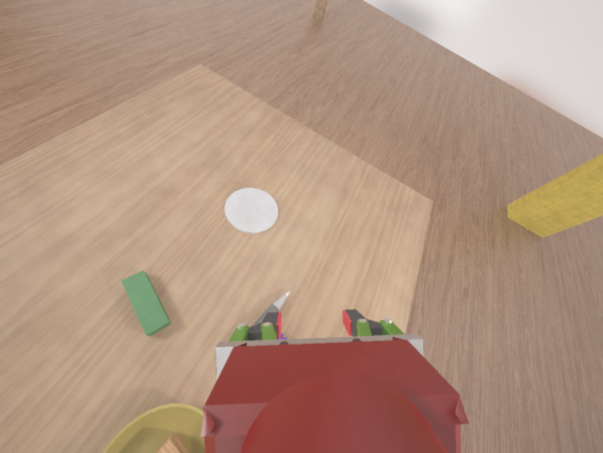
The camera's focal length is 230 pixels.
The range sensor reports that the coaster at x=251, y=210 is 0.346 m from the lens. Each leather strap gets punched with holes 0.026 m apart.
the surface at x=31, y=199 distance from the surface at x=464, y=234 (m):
1.593
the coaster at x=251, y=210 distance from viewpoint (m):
0.346
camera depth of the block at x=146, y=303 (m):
0.246
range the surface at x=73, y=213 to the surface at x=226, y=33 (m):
1.9
